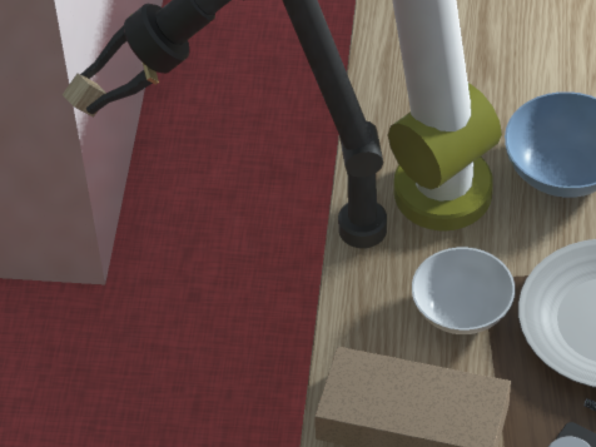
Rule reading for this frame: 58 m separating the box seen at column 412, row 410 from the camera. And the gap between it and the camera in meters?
I think there's been a mix-up: it looks like 2.74 m, not 58 m.
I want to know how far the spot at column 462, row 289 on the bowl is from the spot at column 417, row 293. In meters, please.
0.07 m
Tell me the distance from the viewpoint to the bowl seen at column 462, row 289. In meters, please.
2.92 m
